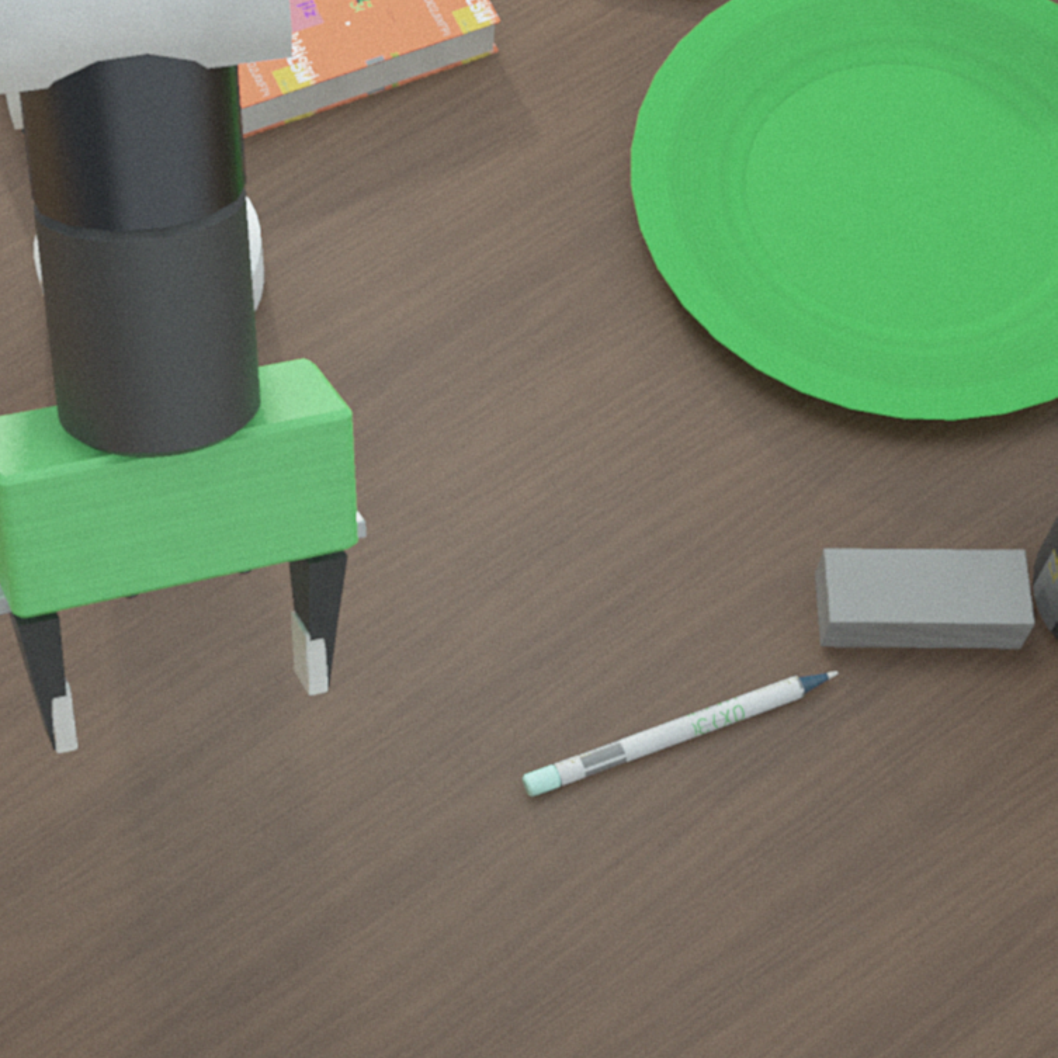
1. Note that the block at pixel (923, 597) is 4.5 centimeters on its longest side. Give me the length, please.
4.5 centimeters
